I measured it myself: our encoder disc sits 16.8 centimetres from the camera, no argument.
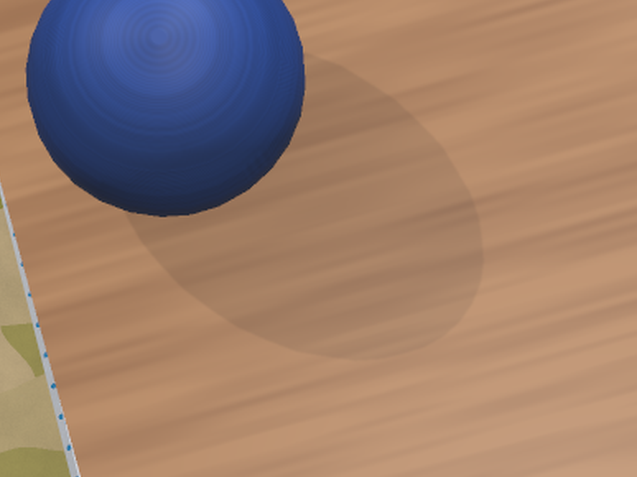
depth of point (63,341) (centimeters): 103.8
